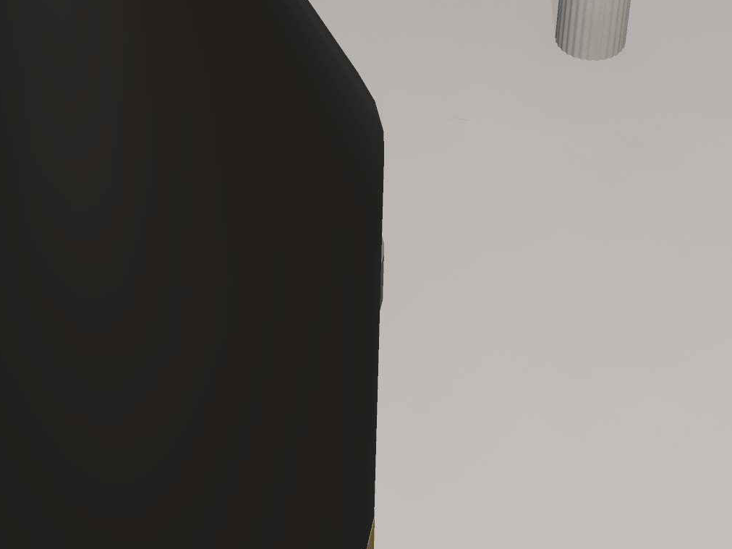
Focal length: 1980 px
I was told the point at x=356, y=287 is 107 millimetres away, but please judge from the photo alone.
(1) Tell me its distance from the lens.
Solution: Around 285 millimetres
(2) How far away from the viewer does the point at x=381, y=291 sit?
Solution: Around 602 millimetres
